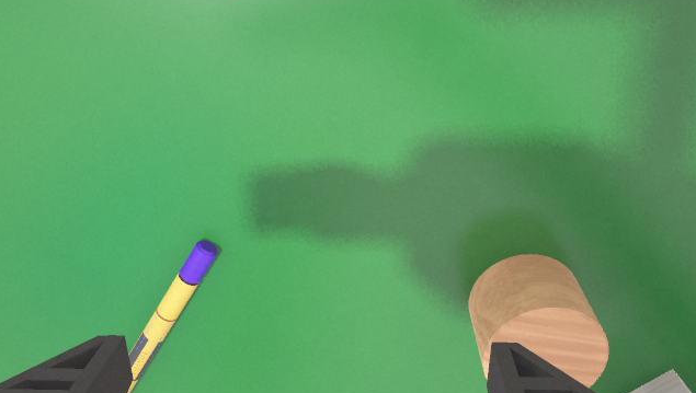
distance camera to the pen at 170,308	0.226 m
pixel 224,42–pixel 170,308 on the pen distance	0.095 m
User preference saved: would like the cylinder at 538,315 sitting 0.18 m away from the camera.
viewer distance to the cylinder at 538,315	0.193 m
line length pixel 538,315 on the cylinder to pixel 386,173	0.066 m
